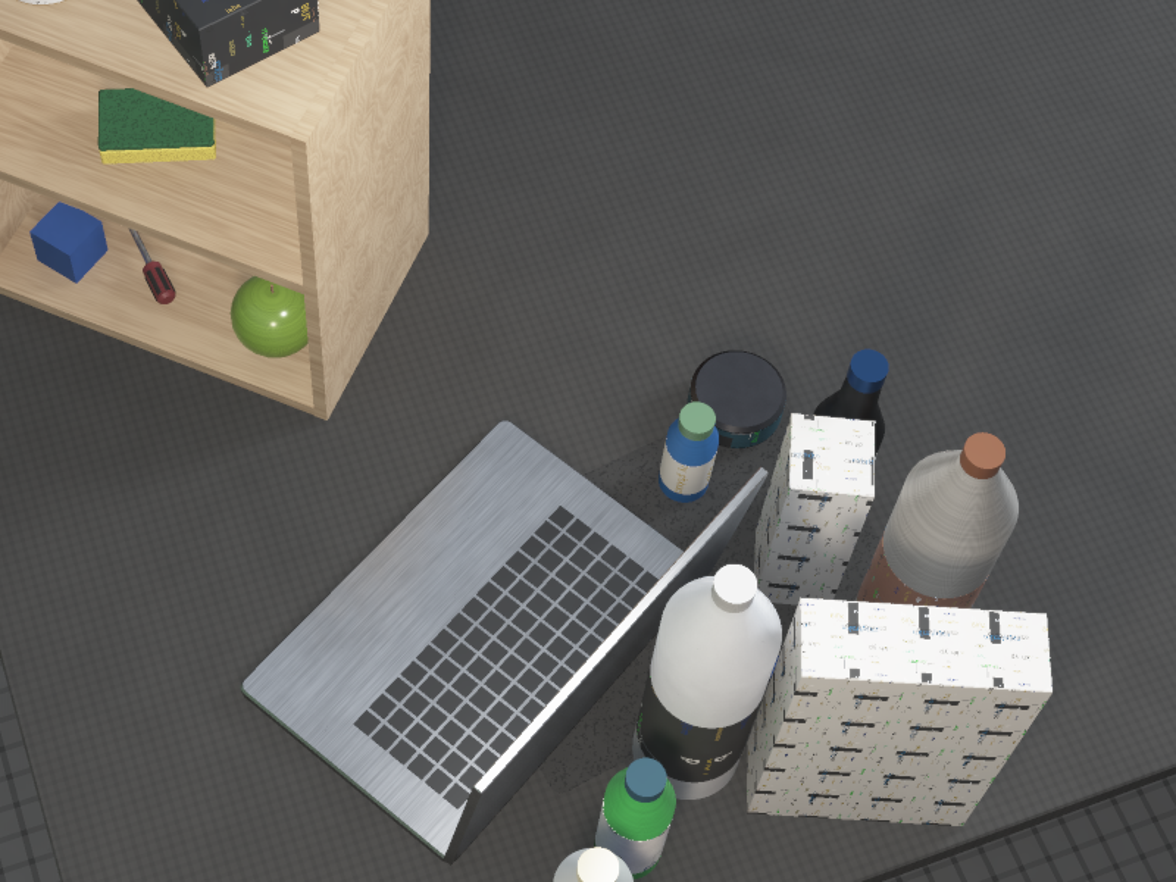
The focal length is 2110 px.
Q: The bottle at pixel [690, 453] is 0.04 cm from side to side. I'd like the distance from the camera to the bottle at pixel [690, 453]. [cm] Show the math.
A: 0.04 cm can't be right, so I'll go by the picture.
Actual size ≈ 4.3 cm
Edge pixels: (664, 446), (714, 457)
Size in the image = √((714 − 664)² + (457 − 446)²) = 51 px
Depth = focal length × actual size ÷ size in the image = 2110 × 4.3 ÷ 51 = 177.9 cm
